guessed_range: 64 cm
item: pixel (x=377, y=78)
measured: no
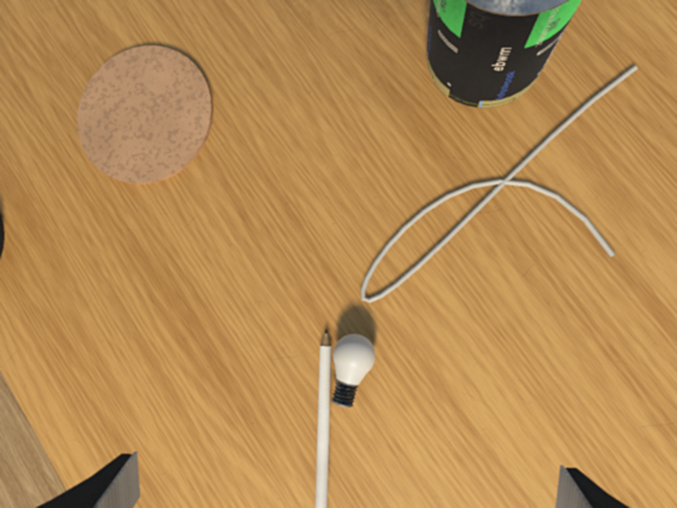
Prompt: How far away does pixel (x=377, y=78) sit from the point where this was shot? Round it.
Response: Around 33 cm

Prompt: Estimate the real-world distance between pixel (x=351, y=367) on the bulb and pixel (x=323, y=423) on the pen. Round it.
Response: Around 4 cm

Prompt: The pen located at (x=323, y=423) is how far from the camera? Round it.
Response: Around 31 cm

